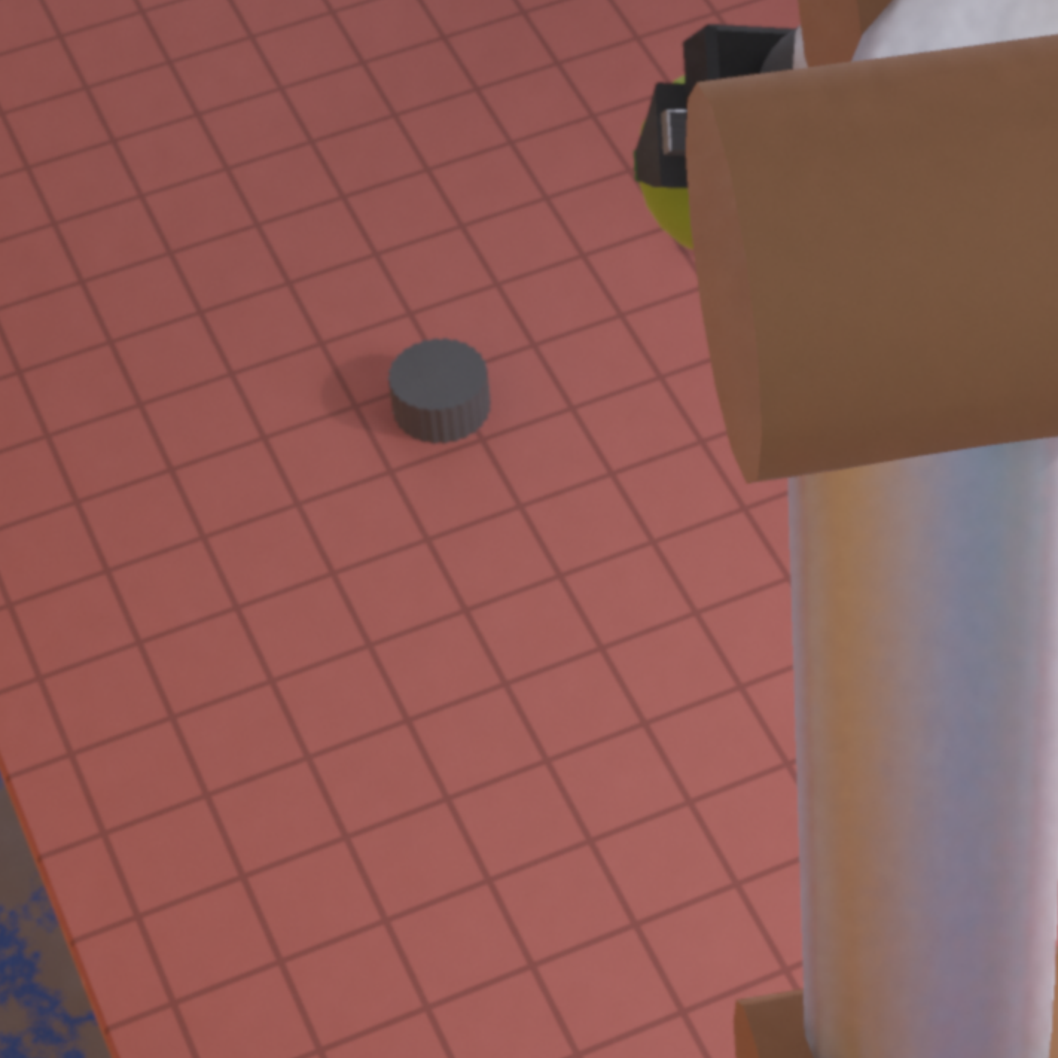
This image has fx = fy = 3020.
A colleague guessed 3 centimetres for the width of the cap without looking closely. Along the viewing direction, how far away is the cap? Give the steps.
True size: about 4.5 cm
Edge pixels: (390, 395), (489, 385)
Apparent size = sqrt((489 - 390)^2 + (395 - 385)^2) = 100 px
Distance from the camera = focal length * true size / apparent size = 3020 * 4.5 / 100 = 135.9 cm
